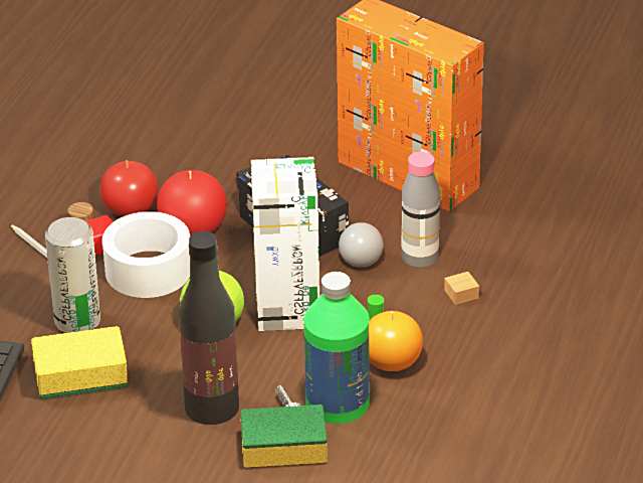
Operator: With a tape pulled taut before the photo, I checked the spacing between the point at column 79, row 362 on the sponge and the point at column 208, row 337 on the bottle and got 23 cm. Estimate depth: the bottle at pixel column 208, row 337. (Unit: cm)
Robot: 323 cm.
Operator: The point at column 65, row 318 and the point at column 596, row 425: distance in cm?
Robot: 78 cm.
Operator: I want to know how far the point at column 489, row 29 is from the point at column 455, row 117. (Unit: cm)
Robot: 54 cm.
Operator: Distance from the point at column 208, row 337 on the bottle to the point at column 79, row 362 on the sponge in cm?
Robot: 23 cm.
